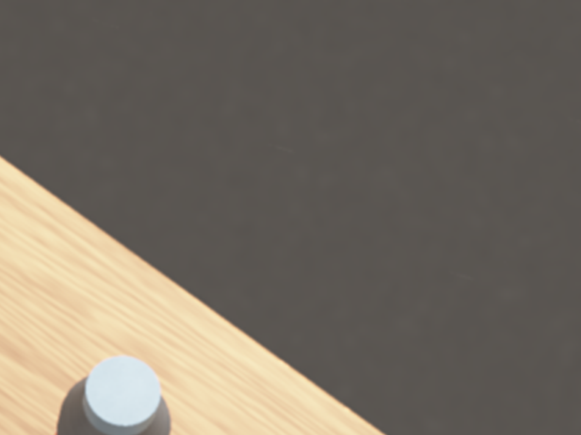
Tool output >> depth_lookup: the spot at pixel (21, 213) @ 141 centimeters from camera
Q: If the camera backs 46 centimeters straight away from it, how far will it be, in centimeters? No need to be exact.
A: 187
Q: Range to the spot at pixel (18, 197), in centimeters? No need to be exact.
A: 141
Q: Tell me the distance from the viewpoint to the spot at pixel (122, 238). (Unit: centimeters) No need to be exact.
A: 233
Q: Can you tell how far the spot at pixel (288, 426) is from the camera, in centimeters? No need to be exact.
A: 138
